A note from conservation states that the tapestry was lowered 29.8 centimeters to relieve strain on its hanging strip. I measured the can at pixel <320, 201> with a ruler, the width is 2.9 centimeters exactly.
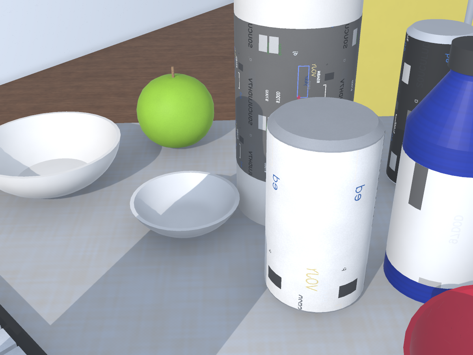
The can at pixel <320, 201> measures 2.9 centimeters across.
